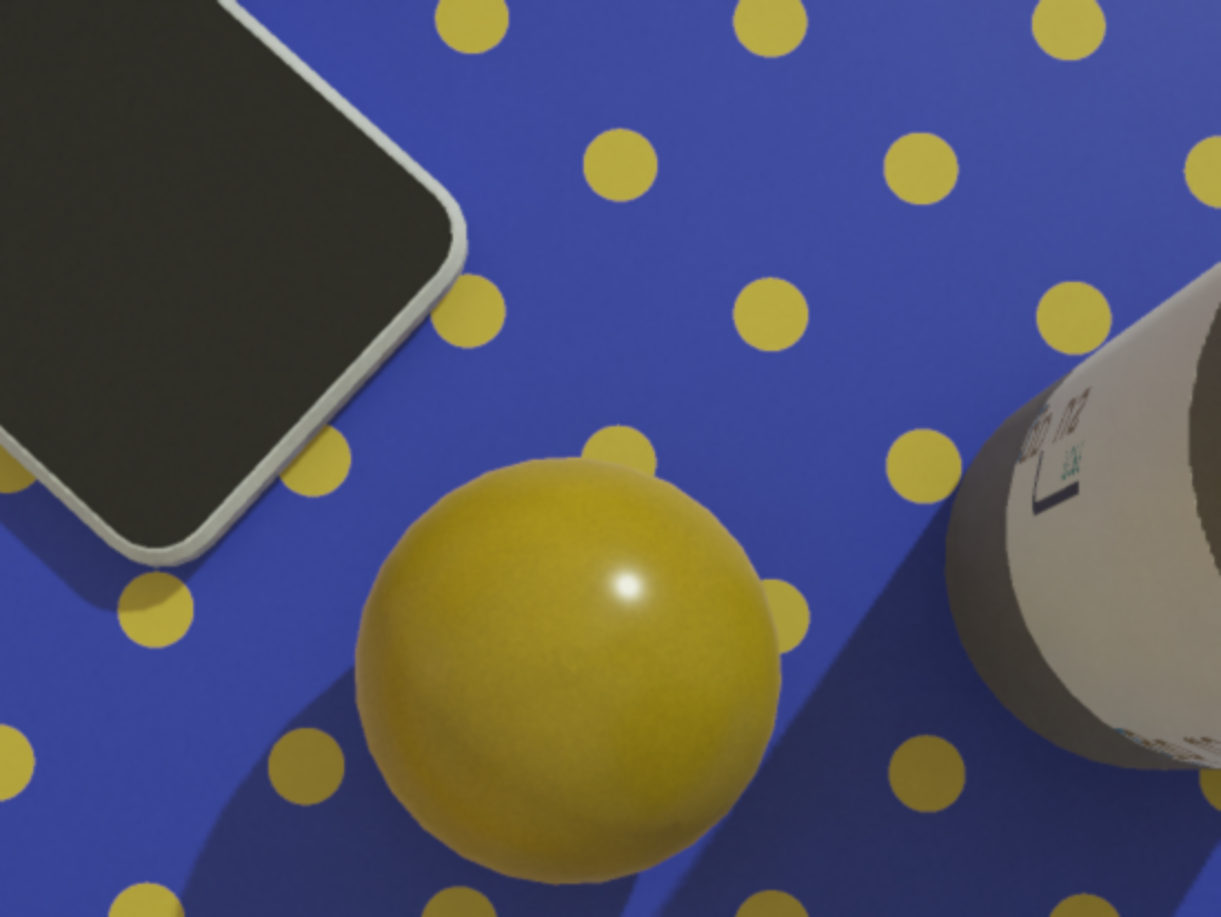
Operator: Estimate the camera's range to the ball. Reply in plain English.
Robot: Somewhere near 259 mm.
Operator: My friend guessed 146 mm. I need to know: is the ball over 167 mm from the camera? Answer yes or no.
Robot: yes
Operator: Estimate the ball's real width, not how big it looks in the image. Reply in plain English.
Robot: Somewhere near 55 mm.
